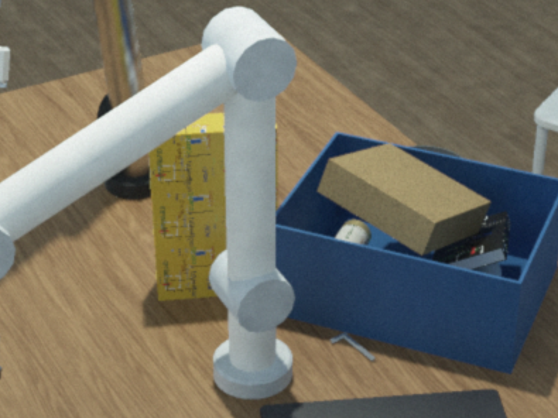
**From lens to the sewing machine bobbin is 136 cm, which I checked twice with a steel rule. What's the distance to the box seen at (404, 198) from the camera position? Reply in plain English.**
The box seen at (404, 198) has a depth from the camera of 214 cm.

